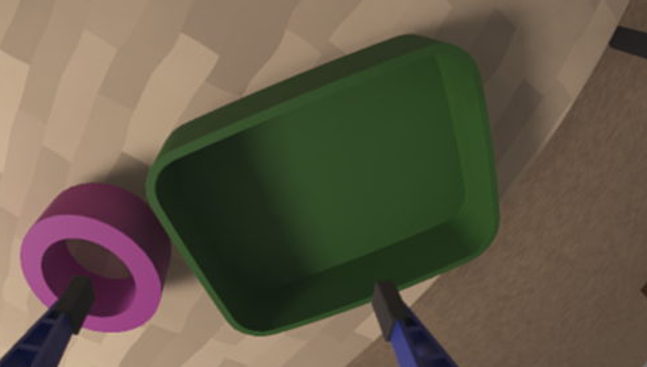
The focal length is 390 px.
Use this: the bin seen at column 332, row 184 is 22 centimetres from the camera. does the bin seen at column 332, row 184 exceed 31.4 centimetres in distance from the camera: no
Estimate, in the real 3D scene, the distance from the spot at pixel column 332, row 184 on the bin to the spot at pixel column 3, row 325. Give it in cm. Straight line: 29.1 centimetres.
